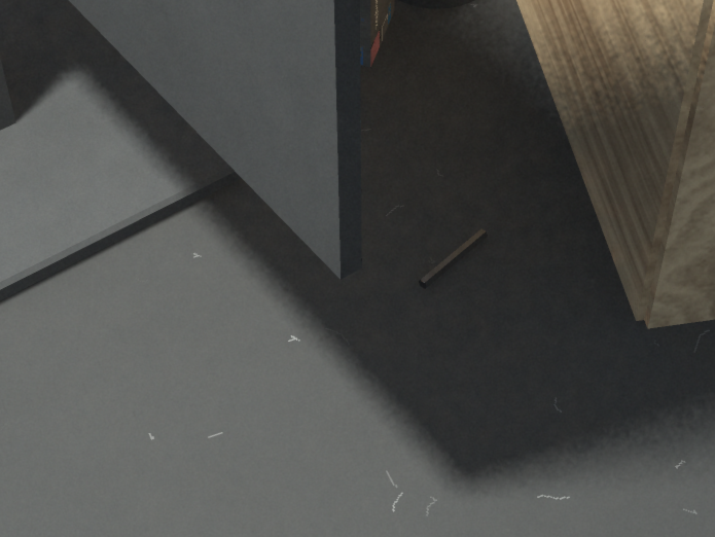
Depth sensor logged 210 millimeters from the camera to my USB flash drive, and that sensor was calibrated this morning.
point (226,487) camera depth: 561 millimeters
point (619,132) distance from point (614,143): 10 millimeters
